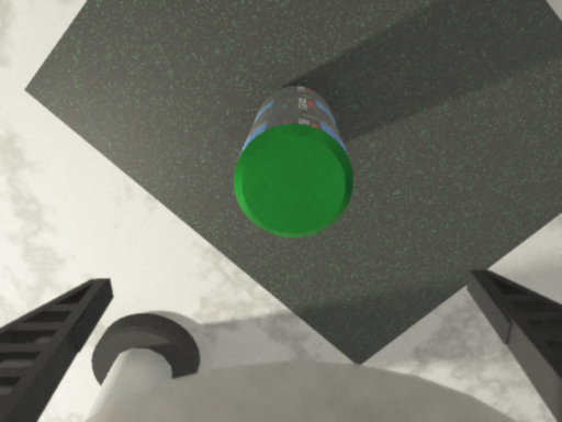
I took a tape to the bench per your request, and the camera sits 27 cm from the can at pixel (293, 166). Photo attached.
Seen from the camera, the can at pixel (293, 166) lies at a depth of 27 cm.
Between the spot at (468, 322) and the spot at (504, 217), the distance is 14 cm.
